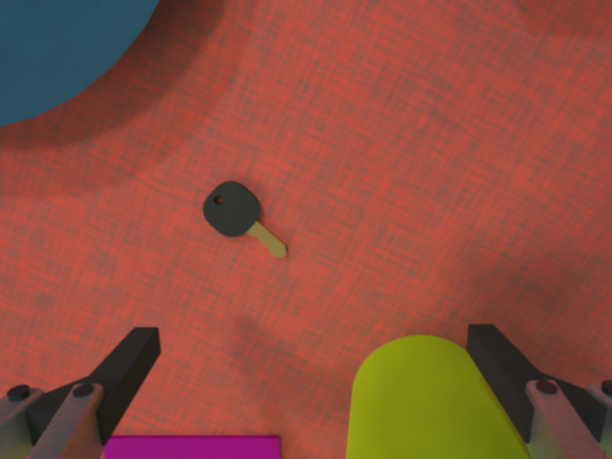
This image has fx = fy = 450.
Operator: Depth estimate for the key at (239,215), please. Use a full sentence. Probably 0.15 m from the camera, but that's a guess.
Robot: Relative to the camera, the key at (239,215) sits at a depth of 0.18 m.
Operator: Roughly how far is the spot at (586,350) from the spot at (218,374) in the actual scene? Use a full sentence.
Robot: As the crow flies, the spot at (586,350) to the spot at (218,374) is 0.16 m.
